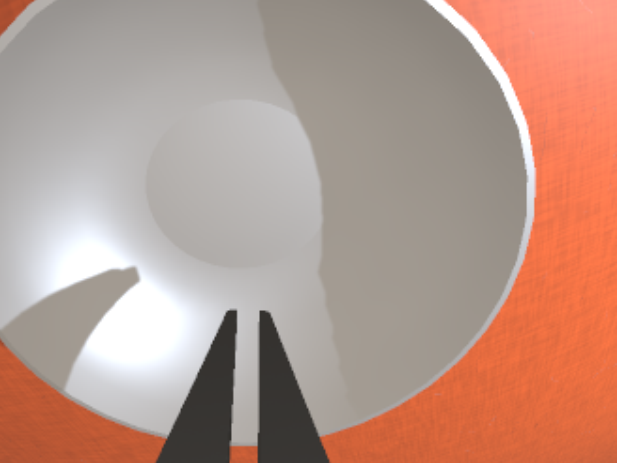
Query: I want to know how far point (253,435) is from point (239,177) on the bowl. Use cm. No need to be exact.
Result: 11cm
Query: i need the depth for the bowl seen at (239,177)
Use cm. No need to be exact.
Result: 17cm
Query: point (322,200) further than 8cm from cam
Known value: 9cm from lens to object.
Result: yes
